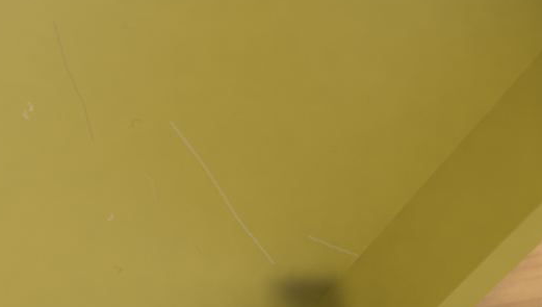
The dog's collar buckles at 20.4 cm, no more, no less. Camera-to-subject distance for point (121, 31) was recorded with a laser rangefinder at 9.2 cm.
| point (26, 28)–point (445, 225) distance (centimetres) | 5.8 |
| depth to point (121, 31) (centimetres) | 9.2 |
